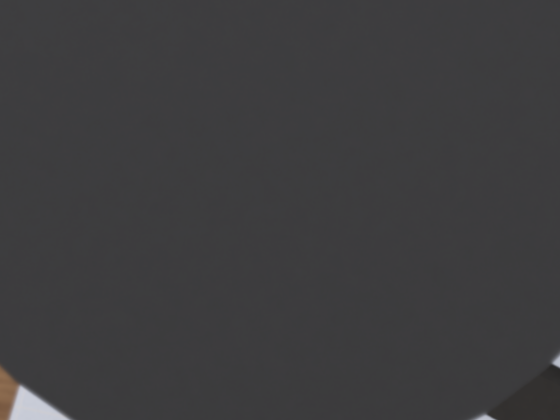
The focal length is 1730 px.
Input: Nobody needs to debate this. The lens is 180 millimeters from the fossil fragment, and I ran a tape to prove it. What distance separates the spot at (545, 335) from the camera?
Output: 116 millimeters
